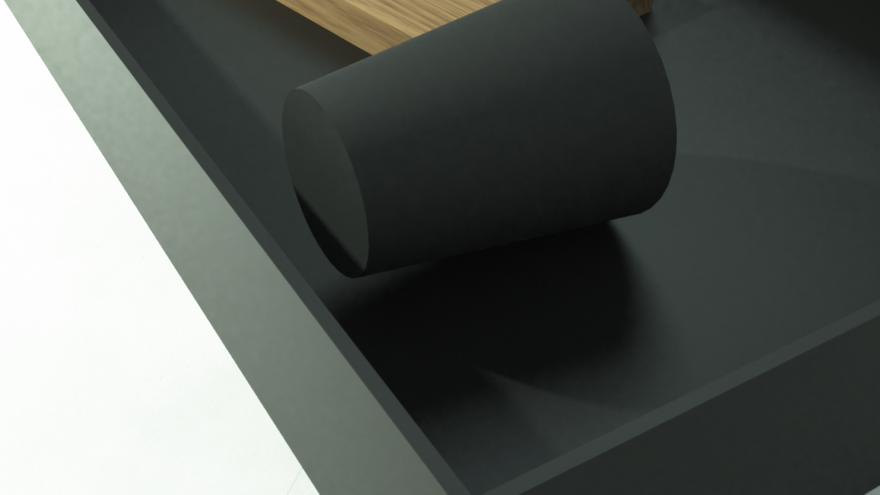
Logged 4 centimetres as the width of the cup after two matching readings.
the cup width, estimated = 4 centimetres.
